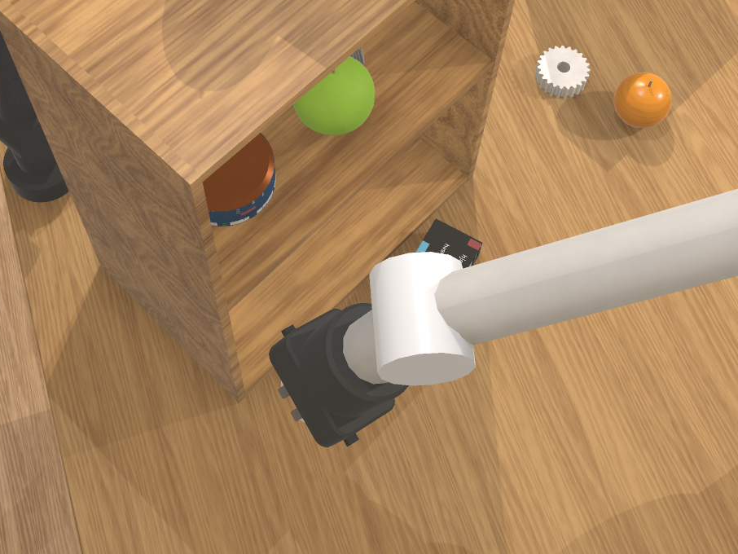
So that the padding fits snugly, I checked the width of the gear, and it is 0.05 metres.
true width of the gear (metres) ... 0.05
